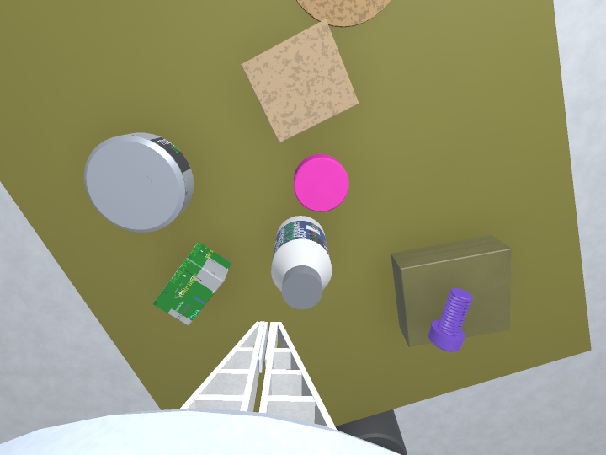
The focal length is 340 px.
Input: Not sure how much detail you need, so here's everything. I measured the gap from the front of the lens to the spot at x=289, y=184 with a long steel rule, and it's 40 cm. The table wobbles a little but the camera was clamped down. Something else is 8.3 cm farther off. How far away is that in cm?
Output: 48.3 cm
